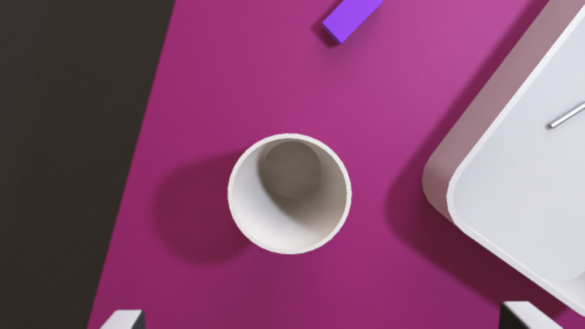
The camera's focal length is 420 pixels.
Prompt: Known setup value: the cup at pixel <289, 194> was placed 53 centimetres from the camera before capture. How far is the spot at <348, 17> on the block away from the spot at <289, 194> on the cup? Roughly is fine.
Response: 22 centimetres

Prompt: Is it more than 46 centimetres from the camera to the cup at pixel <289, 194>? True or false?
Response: True

